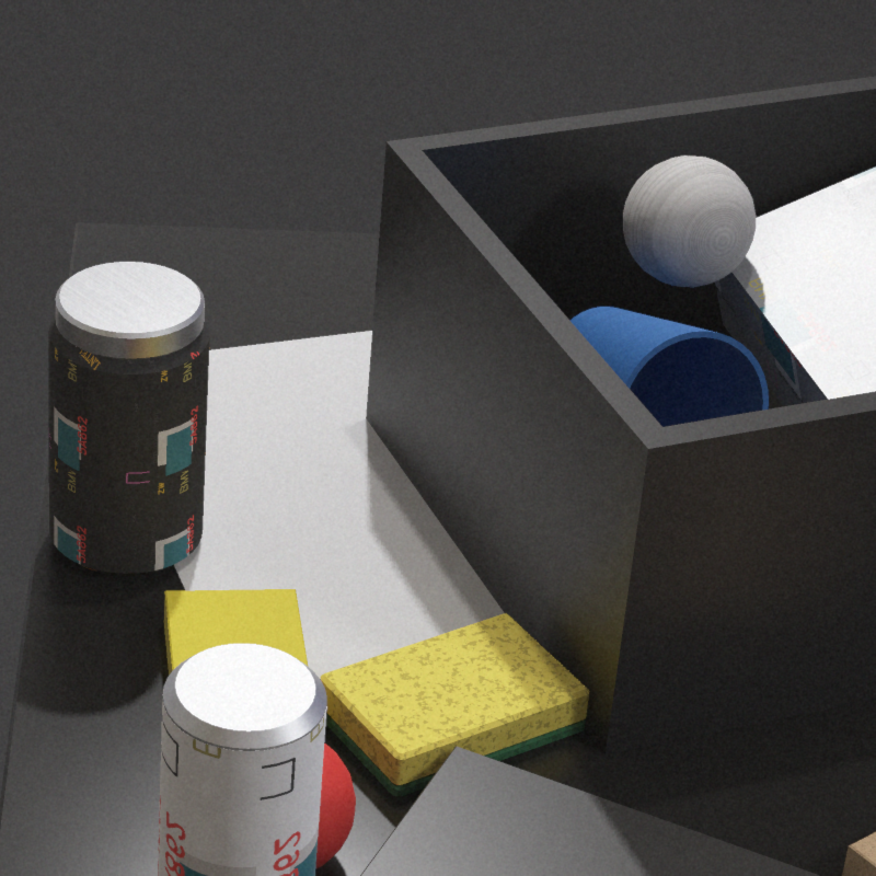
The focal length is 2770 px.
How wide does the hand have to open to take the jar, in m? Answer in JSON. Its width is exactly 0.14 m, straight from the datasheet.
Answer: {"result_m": 0.14}
